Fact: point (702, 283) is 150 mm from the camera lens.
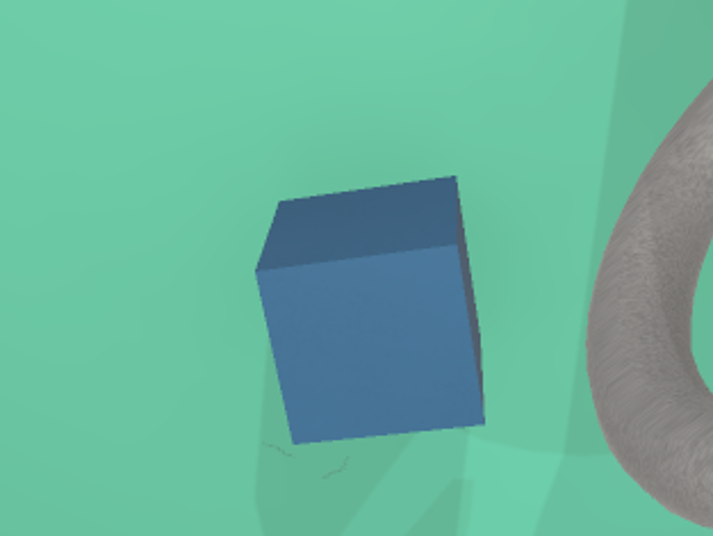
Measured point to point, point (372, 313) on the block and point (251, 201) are 26 mm apart.
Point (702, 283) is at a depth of 150 mm.
